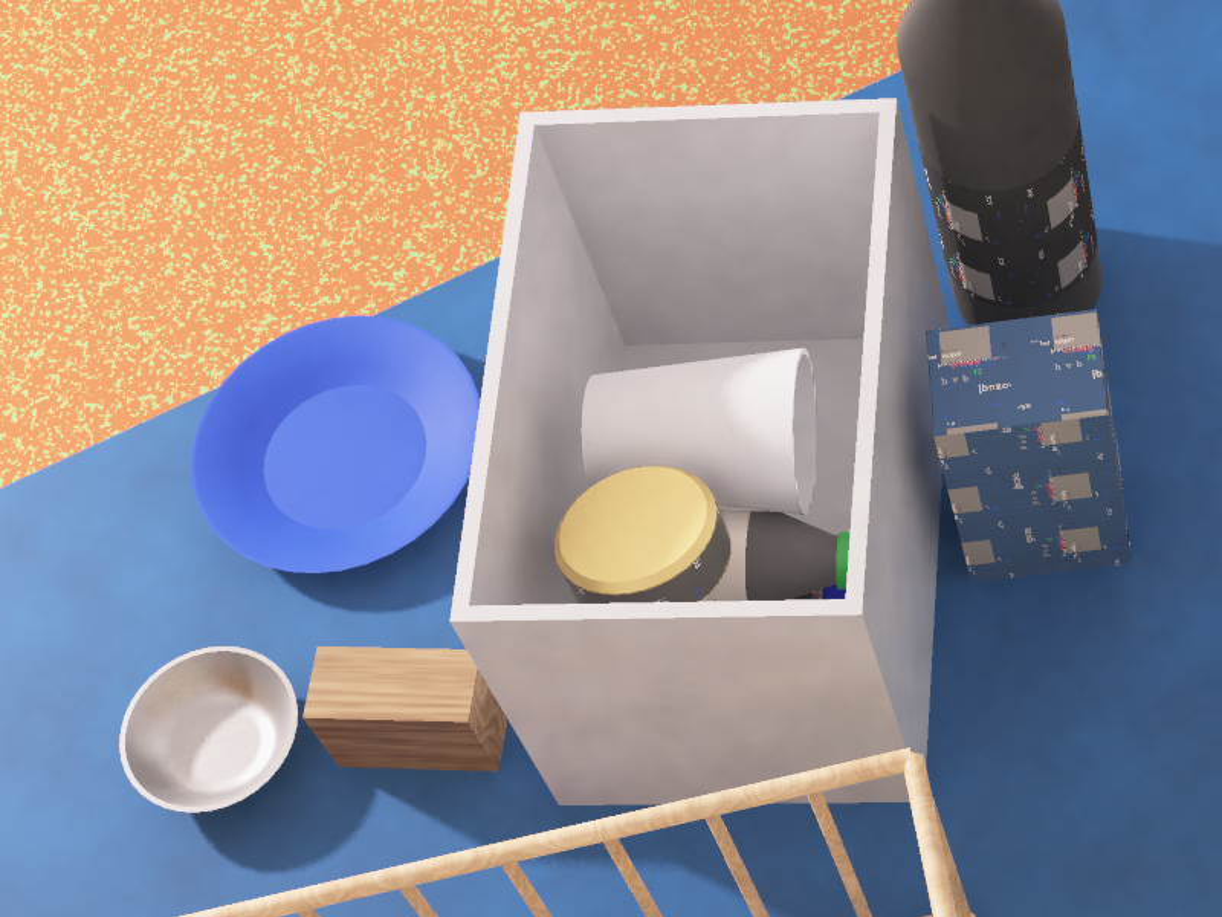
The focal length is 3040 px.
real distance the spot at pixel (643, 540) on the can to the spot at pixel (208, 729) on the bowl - 0.33m
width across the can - 0.09m
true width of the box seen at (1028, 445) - 0.09m
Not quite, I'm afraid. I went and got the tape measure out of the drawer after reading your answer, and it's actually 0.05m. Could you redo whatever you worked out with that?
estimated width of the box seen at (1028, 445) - 0.05m
